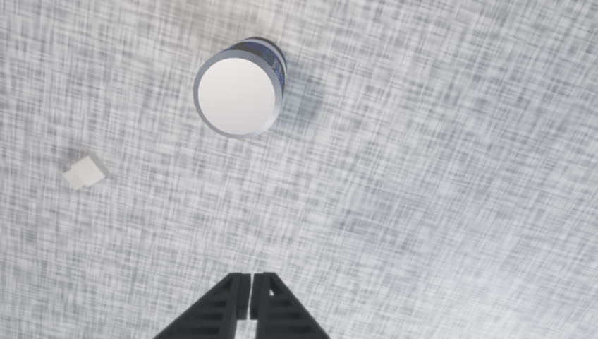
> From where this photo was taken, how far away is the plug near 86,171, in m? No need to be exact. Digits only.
0.39
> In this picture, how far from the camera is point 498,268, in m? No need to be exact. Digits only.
0.44
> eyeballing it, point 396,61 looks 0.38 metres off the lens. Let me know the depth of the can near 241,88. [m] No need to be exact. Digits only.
0.24
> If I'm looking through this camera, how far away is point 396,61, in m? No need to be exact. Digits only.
0.36
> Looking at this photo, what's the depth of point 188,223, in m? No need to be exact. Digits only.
0.42
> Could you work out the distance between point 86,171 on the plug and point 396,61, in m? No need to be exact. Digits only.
0.31
